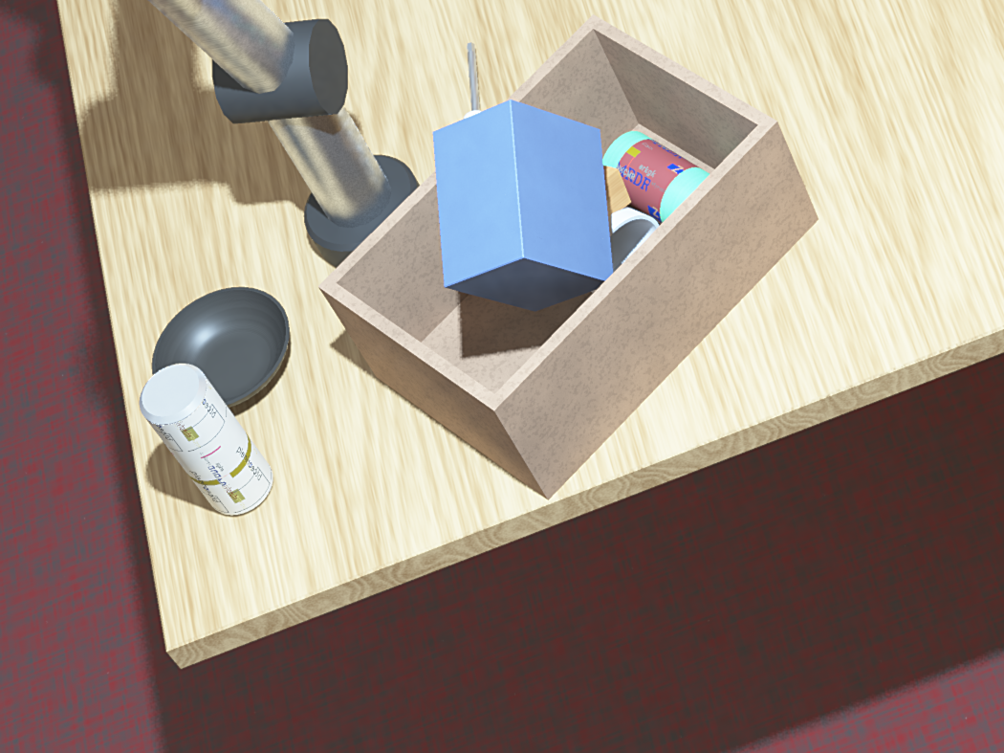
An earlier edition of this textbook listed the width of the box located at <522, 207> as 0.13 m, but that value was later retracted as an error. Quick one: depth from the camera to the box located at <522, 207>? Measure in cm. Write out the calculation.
Real size ≈ 12.2 cm
Opposite edges: (439, 212), (605, 199)
Size in pixels = √((605 − 439)² + (212 − 199)²) = 167 px
Focal length ≈ 3190 px
Distance = focal length × real size / size in pixels = 3190 × 12.2 / 167 = 233.0 cm
